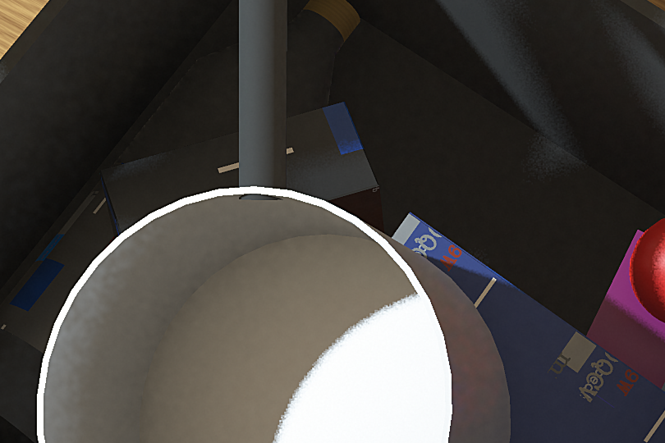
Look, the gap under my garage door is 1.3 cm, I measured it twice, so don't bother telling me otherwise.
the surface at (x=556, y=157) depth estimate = 162 cm
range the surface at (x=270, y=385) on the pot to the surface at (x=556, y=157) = 30 cm
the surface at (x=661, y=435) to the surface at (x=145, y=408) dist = 26 cm
